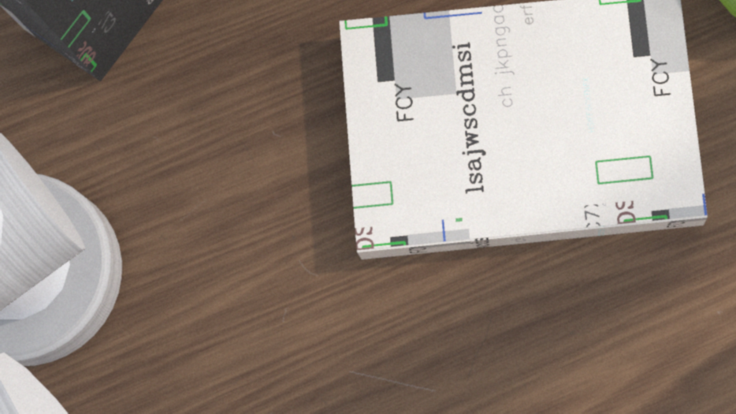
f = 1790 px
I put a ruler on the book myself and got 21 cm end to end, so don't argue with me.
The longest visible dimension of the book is 21 cm.
